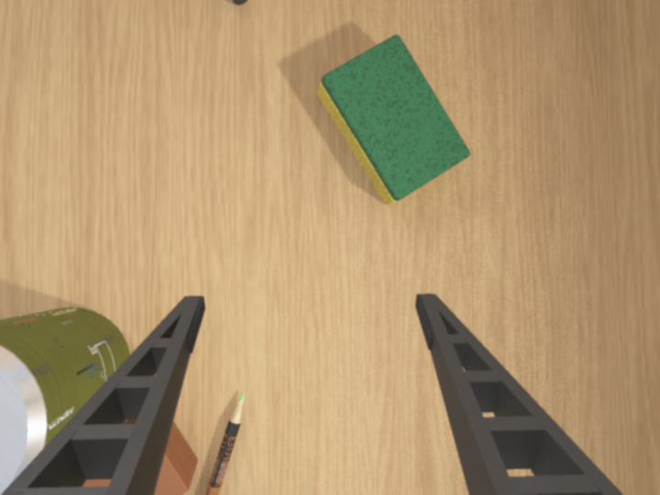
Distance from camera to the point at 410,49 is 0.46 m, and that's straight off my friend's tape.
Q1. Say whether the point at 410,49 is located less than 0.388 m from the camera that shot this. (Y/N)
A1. N

